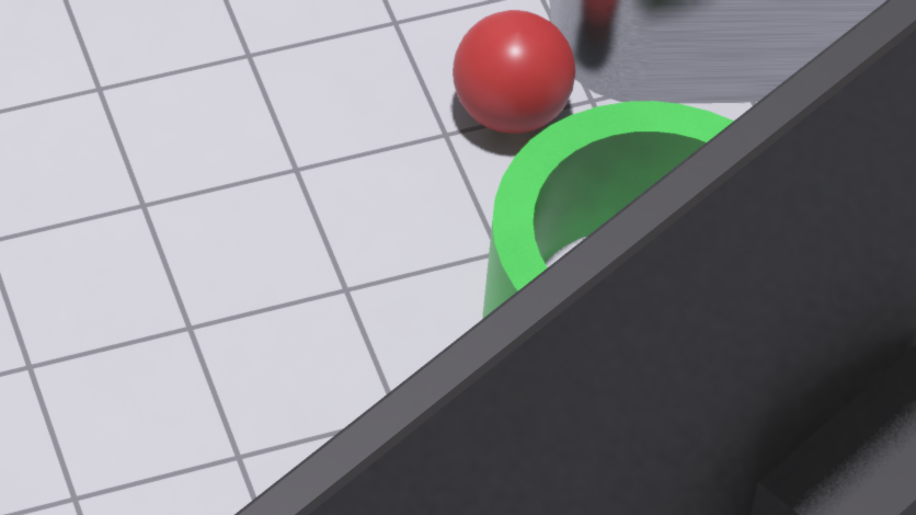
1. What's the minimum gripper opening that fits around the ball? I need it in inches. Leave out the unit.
1.5
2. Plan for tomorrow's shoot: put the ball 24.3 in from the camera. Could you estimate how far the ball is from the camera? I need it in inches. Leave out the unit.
41.9
